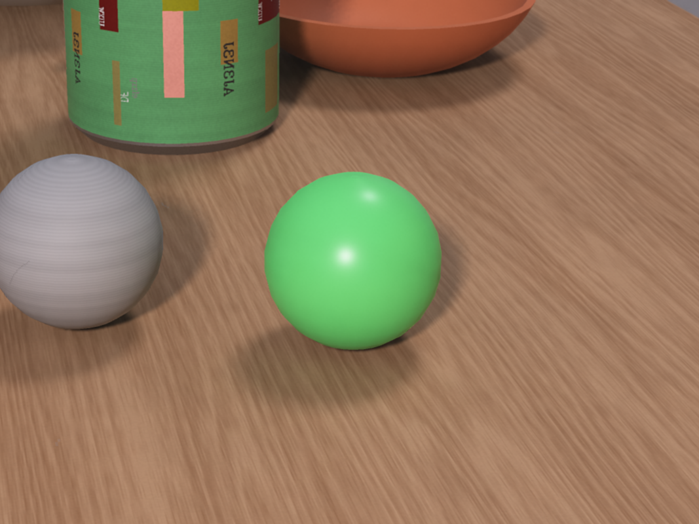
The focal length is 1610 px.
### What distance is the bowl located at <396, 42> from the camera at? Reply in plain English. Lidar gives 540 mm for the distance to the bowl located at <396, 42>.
540 mm, as you mentioned.

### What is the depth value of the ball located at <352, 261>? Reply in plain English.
345 mm from the camera.

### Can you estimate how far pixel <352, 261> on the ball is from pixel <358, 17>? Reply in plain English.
Straight line: 295 mm.

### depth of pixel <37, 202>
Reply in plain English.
354 mm from the camera.

